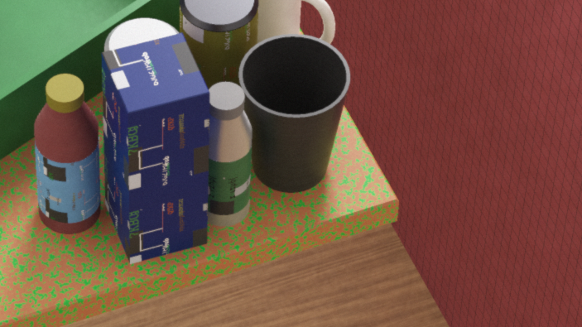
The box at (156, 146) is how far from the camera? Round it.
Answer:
2.3 metres.
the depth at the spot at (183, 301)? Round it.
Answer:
3.3 metres.
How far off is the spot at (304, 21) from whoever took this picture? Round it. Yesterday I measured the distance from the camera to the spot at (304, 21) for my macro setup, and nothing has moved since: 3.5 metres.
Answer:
3.5 metres.
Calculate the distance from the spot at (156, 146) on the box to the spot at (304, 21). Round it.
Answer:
1.3 metres.
